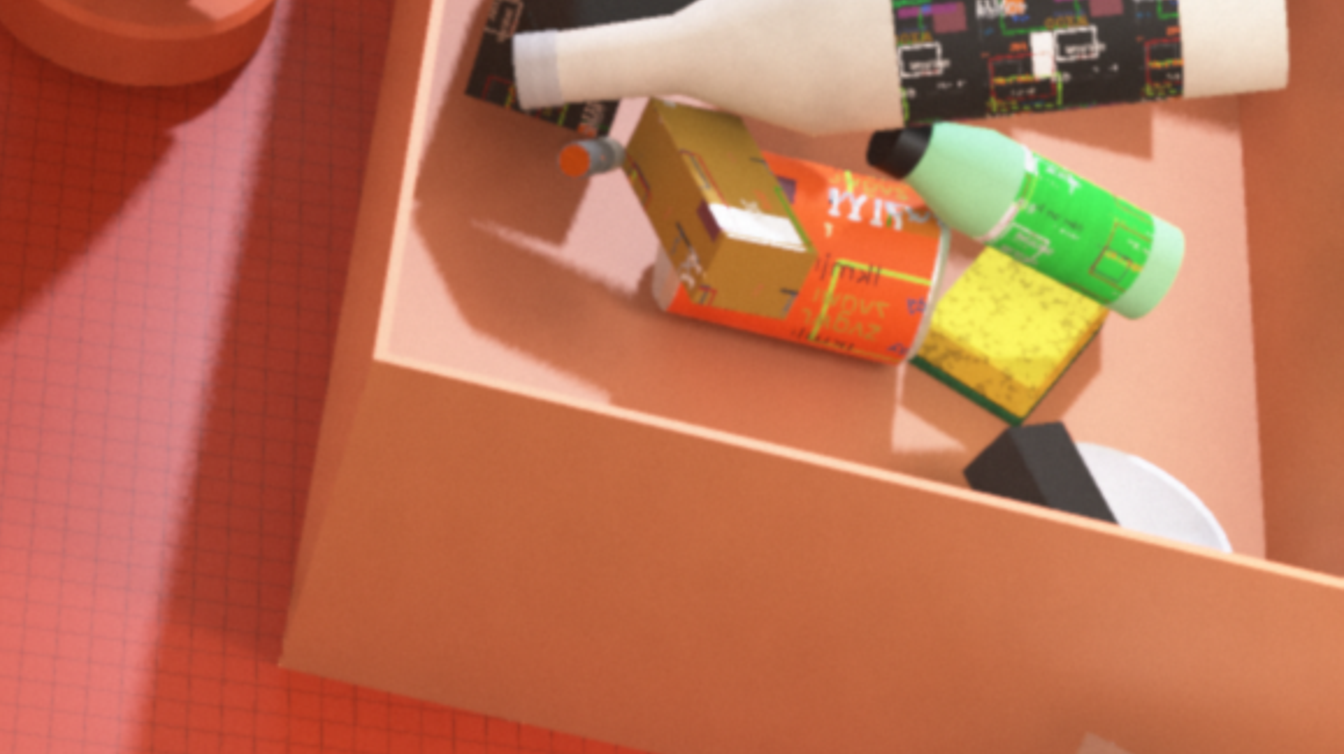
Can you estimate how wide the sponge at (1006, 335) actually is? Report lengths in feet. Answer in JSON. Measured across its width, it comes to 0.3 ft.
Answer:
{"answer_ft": 0.3}
